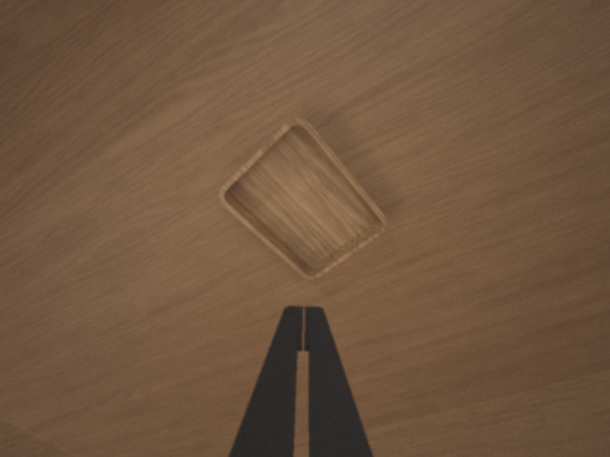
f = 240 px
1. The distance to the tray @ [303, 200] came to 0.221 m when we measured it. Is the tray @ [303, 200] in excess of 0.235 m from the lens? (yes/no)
No
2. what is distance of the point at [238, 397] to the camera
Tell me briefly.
0.369 m from the camera.
